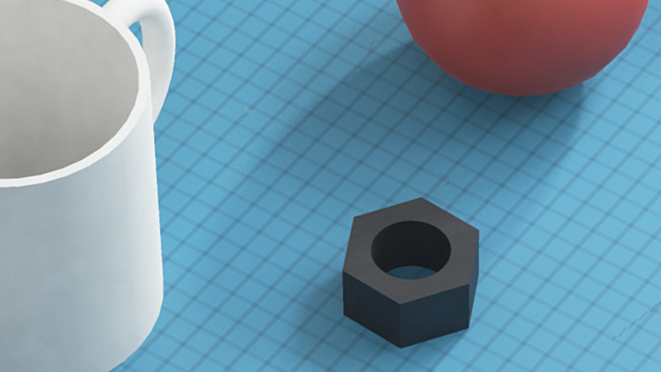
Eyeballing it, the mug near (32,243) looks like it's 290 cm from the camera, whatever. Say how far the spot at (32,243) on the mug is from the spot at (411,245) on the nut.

13 cm.

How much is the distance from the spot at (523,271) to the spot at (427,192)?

4 cm.

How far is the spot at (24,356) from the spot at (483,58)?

17 cm.

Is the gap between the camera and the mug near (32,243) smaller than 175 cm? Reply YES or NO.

YES.

